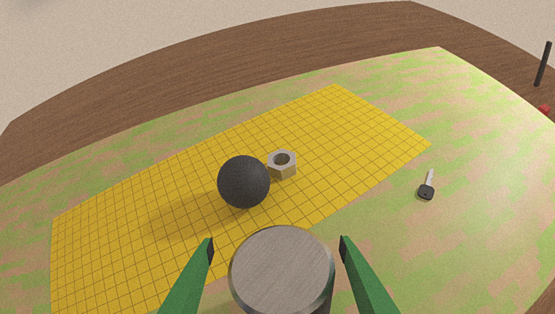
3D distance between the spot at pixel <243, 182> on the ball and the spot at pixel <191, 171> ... 0.146 meters.
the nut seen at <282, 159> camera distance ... 0.39 meters.
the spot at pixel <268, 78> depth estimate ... 2.605 meters.
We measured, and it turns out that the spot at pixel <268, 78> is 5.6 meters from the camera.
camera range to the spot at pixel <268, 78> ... 5.6 meters.
